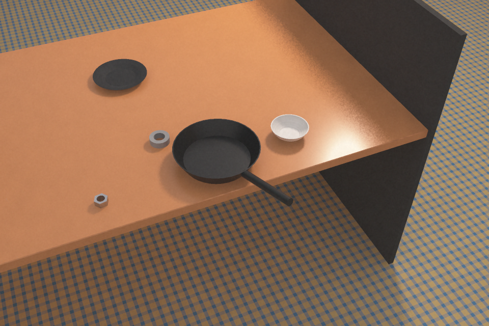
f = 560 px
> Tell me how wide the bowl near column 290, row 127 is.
11 centimeters
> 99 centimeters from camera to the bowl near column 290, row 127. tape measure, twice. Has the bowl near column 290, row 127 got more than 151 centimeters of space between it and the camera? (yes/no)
No
